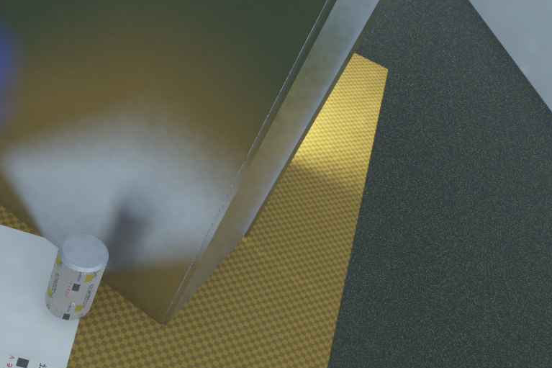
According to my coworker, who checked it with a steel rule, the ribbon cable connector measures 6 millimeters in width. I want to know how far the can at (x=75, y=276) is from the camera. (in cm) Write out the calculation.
True span ≈ 6.3 cm
Endpoints: (53, 269), (98, 284)
Span in pixels = √((98 − 53)² + (284 − 269)²) = 47 px
Focal length ≈ 700 px
Distance from the camera = focal length × true span ÷ span in pixels = 700 × 6.3 ÷ 47 = 93.8 cm
